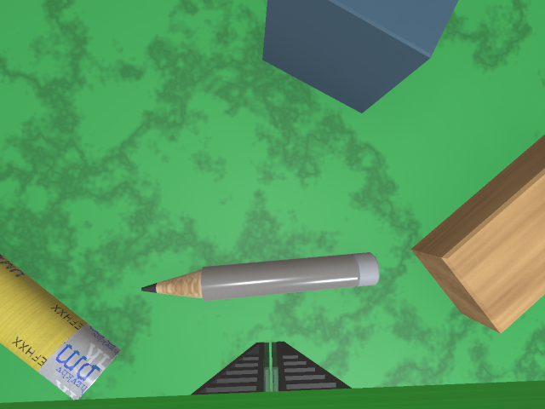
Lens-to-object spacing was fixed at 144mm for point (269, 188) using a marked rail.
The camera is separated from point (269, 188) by 144mm.
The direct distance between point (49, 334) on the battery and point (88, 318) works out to 21mm.
